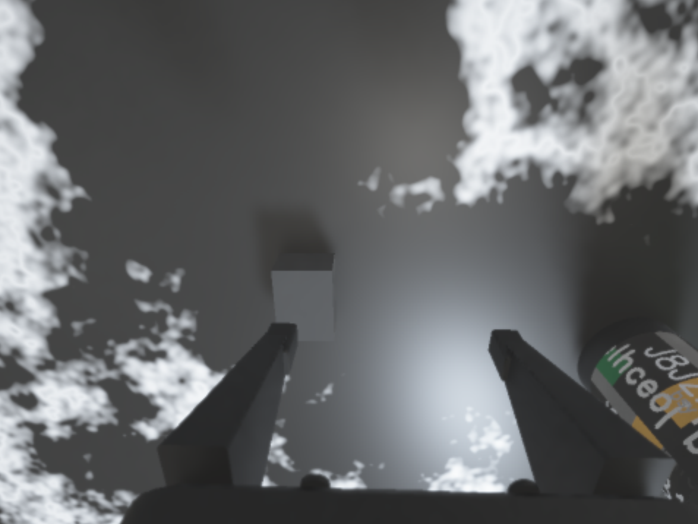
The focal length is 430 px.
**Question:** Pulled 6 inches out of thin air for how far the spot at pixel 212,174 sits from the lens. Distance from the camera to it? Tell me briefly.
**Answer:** 8 inches.

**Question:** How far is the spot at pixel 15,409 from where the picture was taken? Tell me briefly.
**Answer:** Looks like 10 inches.

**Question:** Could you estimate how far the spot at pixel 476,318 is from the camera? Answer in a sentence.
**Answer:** I'd say 8 inches.

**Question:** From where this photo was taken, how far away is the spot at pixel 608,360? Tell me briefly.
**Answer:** Depth: 8 inches.

